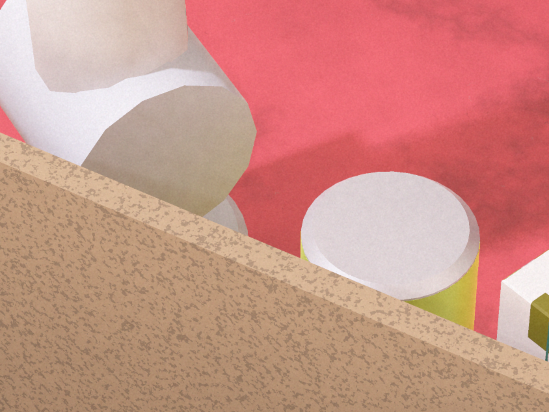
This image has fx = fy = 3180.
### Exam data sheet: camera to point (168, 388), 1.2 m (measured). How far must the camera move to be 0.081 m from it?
1.119 m

